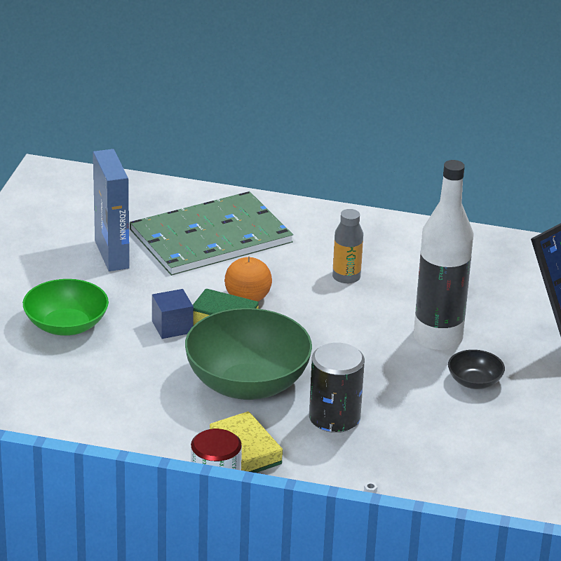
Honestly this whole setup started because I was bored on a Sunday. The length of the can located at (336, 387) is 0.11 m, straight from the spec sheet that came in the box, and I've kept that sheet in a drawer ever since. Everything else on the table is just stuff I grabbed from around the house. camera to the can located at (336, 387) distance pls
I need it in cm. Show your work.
Actual span = 11.0 cm (as stated)
Opposite edges: (334, 432), (339, 343)
Apparent span = sqrt((339 - 334)^2 + (432 - 343)^2) = 89 px
Focal length: about 1980 px
Distance = focal length * actual span / apparent span = 1980 * 11.0 / 89 = 244.7 cm
